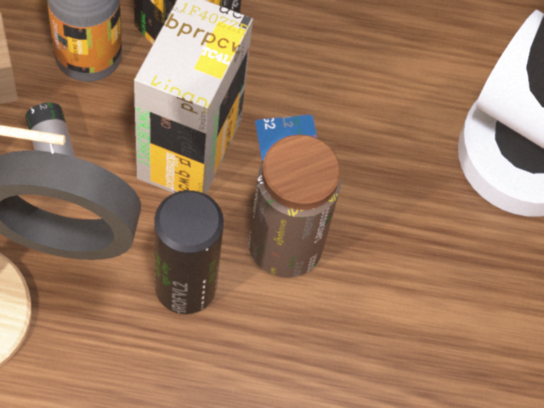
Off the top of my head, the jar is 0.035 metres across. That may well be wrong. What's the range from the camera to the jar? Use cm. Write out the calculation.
Physical size ≈ 6.4 cm
Edge pixels: (255, 196), (332, 215)
Size in pixels = √((332 − 255)² + (215 − 196)²) = 79 px
Focal length ≈ 1270 px
Distance = focal length × physical size / size in pixels = 1270 × 6.4 / 79 = 102.9 cm
